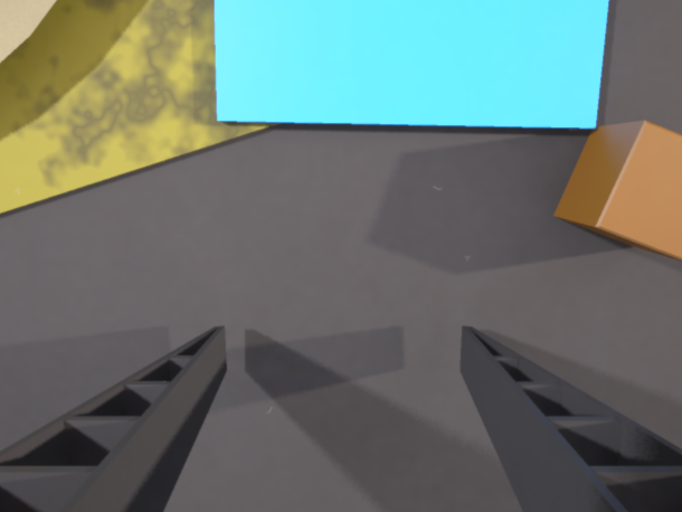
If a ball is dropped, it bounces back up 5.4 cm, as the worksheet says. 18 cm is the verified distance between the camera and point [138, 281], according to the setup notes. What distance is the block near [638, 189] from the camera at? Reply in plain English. It's 14.3 cm away.
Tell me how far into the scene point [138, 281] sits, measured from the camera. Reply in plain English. Depth: 18 cm.
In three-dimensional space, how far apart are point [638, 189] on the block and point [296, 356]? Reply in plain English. Straight line: 11.9 cm.
